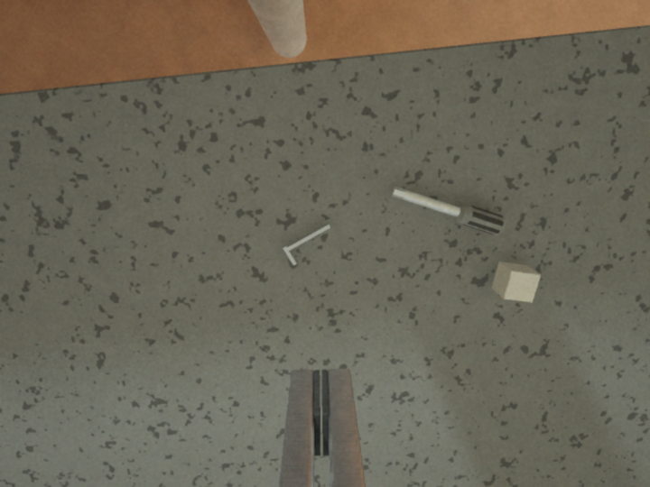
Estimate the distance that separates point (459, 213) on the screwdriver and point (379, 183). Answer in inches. 3in.
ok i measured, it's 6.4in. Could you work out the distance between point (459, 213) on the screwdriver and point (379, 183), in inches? 6.4in.
